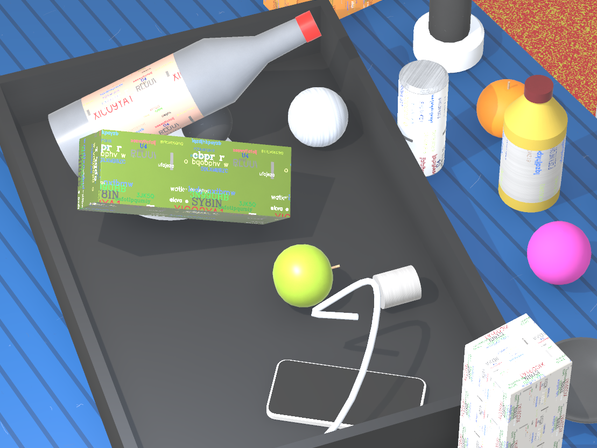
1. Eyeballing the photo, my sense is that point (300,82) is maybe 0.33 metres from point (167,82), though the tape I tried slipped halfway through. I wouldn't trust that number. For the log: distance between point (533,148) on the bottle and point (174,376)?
Close to 0.45 metres.
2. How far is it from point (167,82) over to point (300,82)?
Straight line: 0.24 metres.
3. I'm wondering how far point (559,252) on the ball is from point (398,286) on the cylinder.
Looks like 0.17 metres.
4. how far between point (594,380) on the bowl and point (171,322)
Approximately 0.44 metres.
